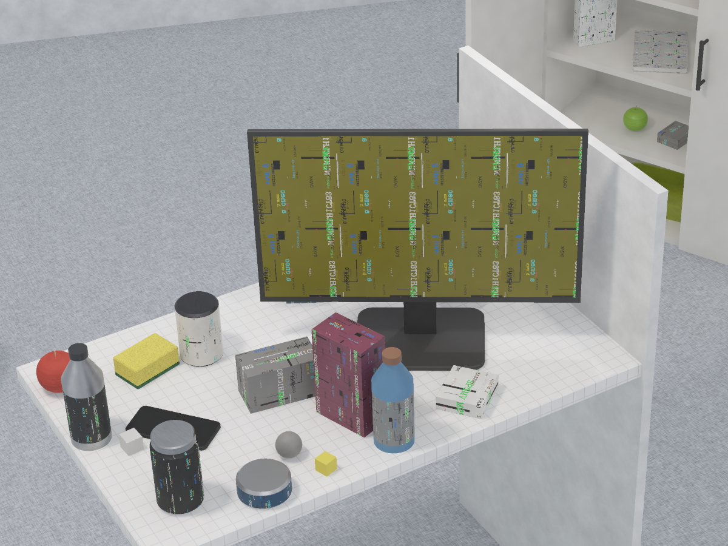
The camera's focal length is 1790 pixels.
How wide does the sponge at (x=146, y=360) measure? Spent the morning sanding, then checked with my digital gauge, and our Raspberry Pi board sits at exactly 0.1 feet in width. about 0.2 feet
